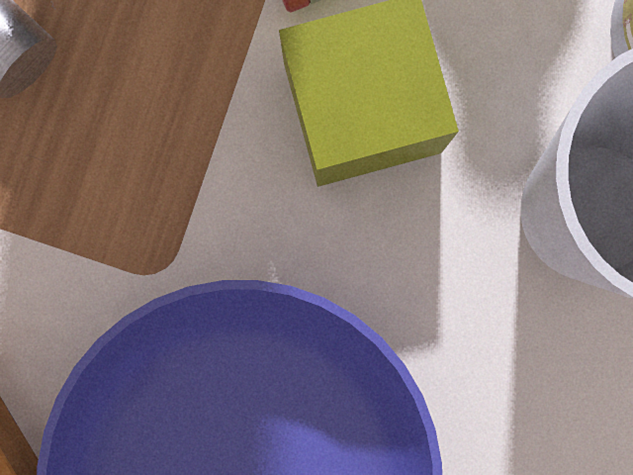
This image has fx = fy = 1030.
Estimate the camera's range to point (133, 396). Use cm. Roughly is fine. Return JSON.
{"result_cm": 34}

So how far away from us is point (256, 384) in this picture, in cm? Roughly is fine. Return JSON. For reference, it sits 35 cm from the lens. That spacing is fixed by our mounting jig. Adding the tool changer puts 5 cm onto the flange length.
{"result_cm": 35}

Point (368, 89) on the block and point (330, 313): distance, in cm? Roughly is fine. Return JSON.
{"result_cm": 7}

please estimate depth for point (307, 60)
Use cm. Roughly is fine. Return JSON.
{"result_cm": 32}

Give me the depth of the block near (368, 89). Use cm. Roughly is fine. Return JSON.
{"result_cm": 32}

